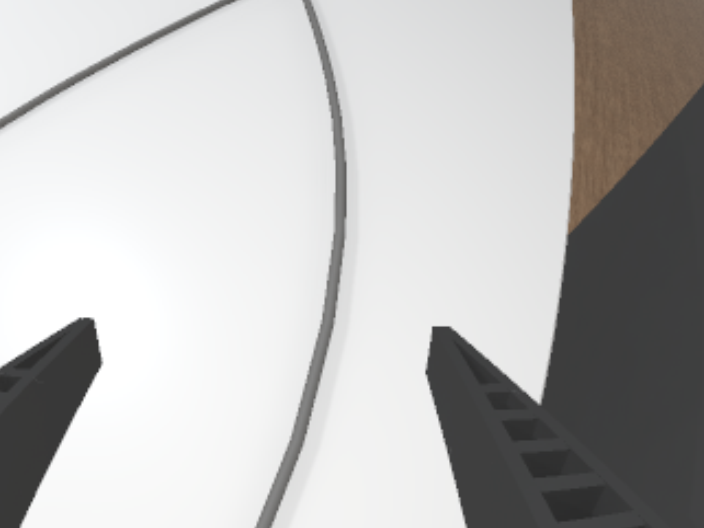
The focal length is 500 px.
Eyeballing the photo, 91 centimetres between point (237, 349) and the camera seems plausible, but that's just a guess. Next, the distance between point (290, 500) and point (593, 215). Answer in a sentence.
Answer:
That's roughly 96.3 centimetres.
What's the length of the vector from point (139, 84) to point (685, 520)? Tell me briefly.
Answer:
Somewhere around 59.1 centimetres.
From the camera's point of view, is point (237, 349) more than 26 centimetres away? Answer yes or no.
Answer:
No.
